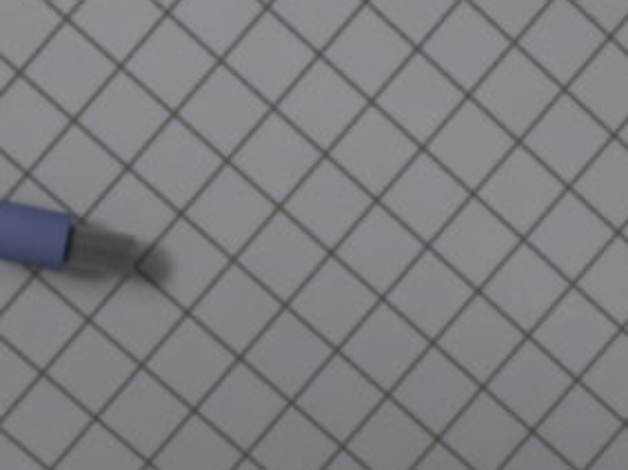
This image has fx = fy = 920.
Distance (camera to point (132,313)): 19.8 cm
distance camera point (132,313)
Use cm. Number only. 19.8
